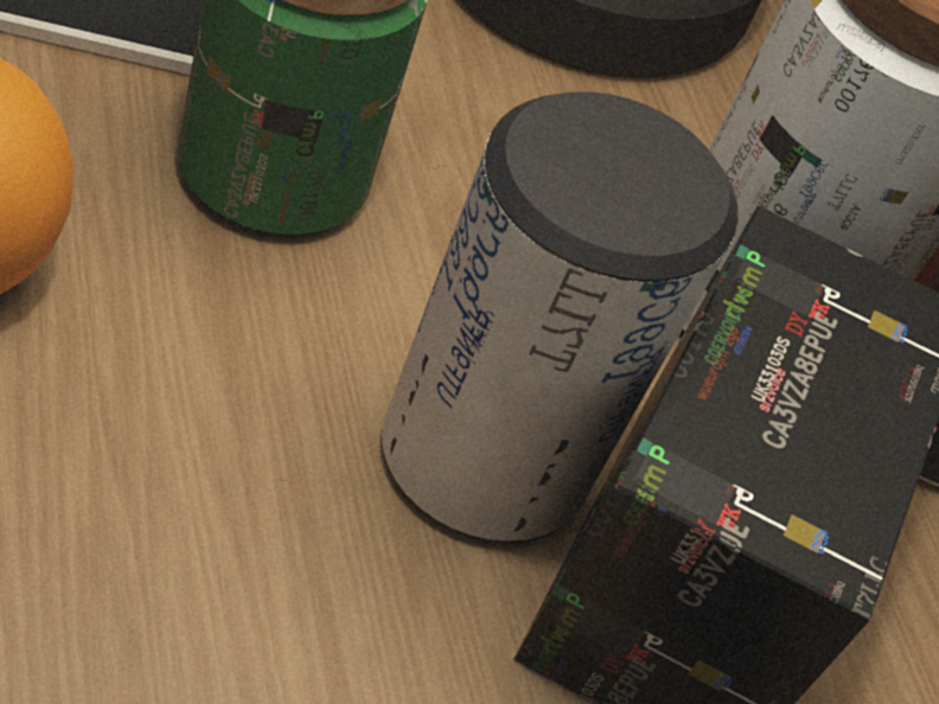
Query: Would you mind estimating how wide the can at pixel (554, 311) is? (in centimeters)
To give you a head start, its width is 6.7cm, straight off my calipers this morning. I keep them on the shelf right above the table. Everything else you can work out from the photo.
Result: 6.7cm
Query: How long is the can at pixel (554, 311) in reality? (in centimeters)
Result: 14cm
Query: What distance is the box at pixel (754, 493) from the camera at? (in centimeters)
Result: 42.5cm
